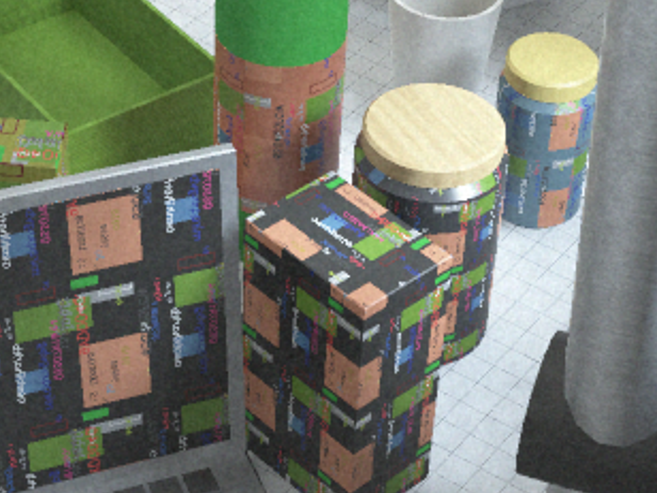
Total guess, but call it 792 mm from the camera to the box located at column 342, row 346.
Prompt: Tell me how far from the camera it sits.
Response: 1030 mm.

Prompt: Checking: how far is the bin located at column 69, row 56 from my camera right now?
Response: 1412 mm.

